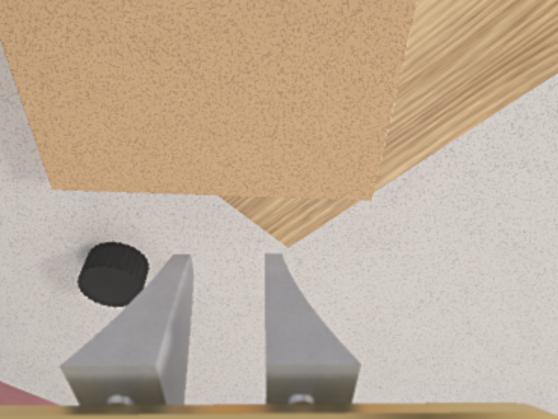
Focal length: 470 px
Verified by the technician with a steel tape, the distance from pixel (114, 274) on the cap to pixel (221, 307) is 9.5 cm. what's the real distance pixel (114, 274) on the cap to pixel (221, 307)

9.5 cm

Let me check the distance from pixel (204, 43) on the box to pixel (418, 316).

27.5 cm

